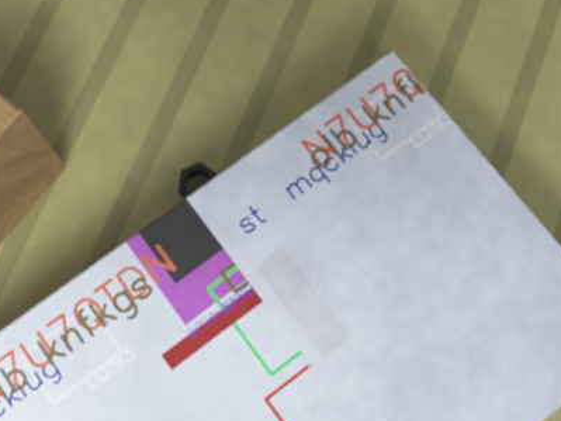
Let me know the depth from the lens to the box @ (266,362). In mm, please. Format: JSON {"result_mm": 279}
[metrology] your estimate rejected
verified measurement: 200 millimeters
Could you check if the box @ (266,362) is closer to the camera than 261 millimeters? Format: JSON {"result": true}
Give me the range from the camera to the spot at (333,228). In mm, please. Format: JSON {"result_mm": 209}
